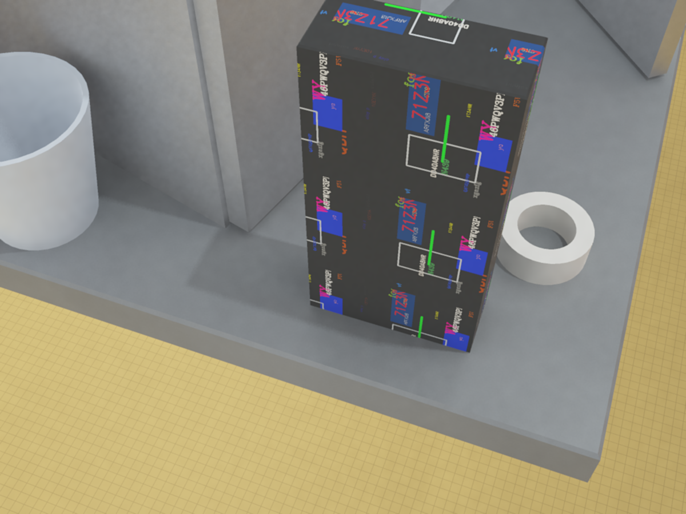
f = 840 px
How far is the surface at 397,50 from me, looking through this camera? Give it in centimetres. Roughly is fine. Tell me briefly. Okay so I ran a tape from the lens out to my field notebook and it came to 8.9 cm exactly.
Maybe 31 cm.
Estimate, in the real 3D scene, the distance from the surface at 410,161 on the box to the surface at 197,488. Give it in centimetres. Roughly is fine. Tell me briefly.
Around 107 cm.
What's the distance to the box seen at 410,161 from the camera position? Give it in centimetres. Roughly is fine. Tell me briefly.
34 cm, roughly.
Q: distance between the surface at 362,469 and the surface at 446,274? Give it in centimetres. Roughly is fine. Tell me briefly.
About 99 cm apart.
